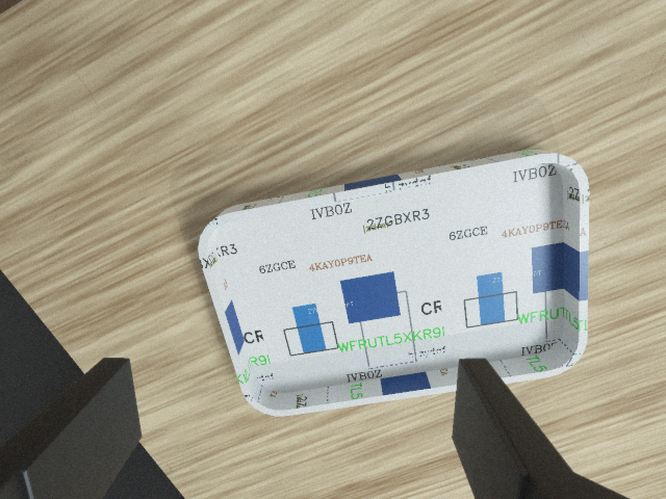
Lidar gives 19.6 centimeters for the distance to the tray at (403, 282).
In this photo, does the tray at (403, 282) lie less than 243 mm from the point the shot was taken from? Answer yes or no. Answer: yes
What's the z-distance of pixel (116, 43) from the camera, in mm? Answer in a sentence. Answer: That's 165 mm.
